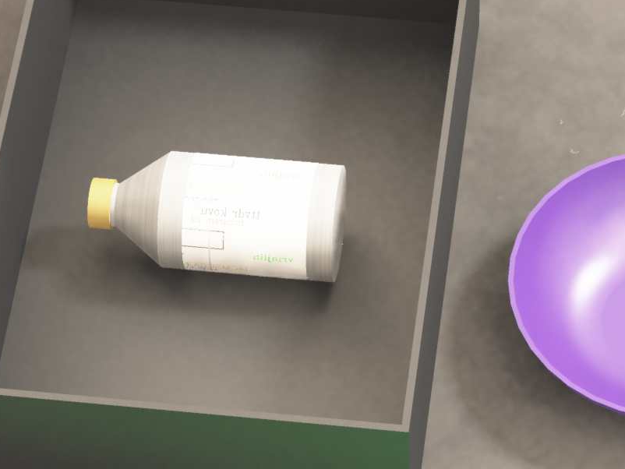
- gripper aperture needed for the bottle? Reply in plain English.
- The physical width of the bottle comes out to 7 cm.
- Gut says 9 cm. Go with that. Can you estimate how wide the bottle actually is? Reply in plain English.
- The width across the bottle works out to 7 cm.
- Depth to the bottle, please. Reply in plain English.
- Relative to the camera, the bottle sits at a depth of 206 cm.
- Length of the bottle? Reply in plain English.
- The true length of the bottle, not its pixel size, is 15 cm.
